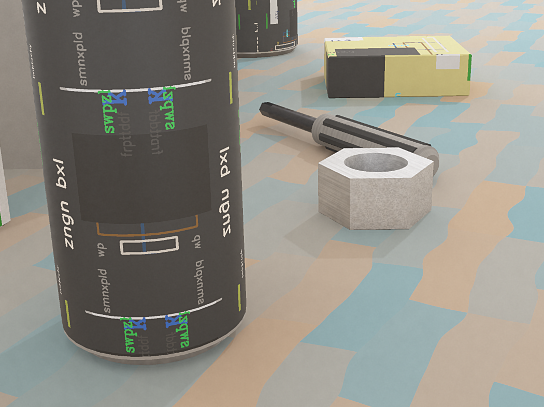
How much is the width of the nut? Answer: Around 0.044 m across.
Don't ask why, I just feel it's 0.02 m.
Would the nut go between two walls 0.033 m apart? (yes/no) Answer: No.
